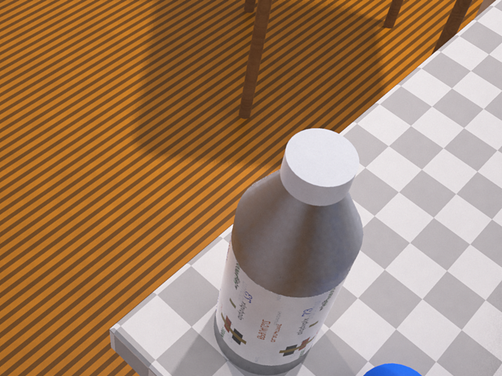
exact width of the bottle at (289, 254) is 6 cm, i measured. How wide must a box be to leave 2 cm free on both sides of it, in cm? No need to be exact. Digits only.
10
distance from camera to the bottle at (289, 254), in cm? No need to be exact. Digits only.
31
